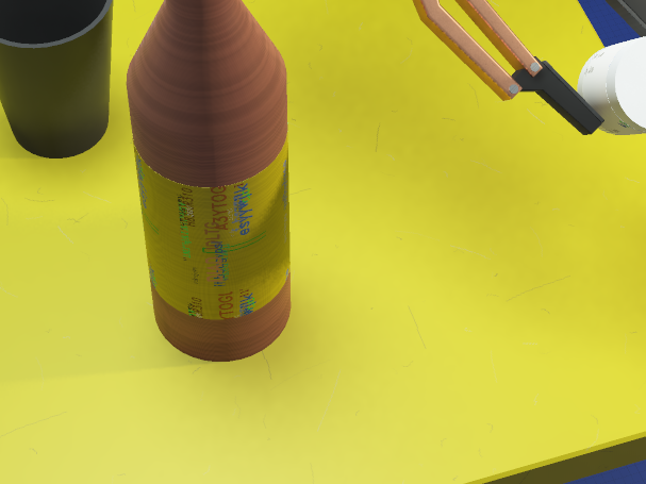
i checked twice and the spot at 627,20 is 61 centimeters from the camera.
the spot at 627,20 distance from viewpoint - 61 centimeters
